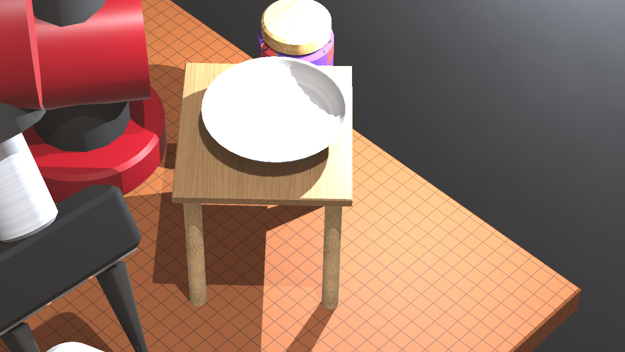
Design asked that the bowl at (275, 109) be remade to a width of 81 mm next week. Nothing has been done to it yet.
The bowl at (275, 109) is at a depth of 1178 mm.
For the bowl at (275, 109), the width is 109 mm.
